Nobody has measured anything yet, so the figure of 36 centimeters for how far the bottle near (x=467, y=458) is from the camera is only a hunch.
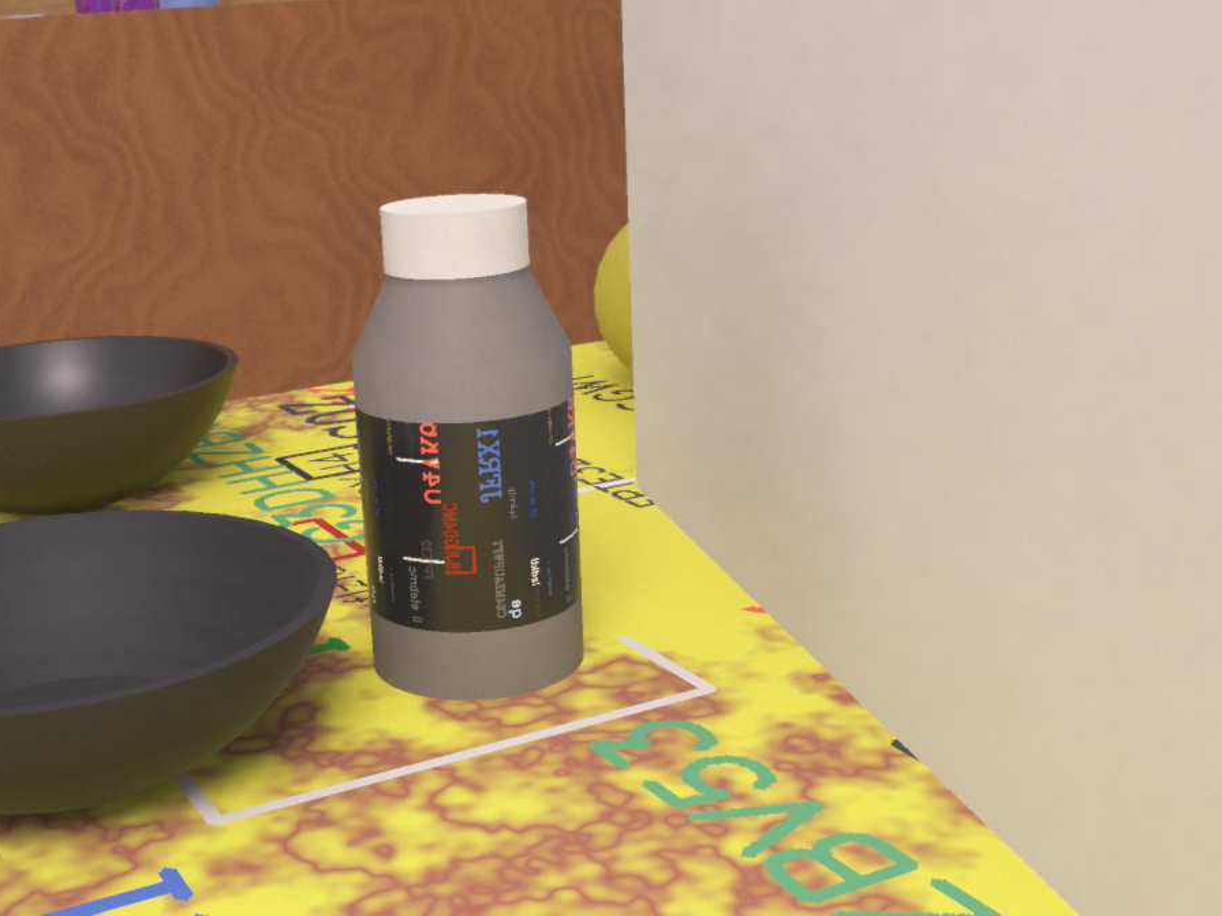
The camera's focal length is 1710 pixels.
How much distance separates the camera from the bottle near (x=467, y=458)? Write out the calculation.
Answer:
Physical size ≈ 4.5 cm
Edges: (358, 453), (575, 441)
Size in pixels = sqrt((575 - 358)^2 + (453 - 441)^2) = 217 px
Depth = focal length * physical size / size in pixels = 1710 * 4.5 / 217 = 35.5 cm
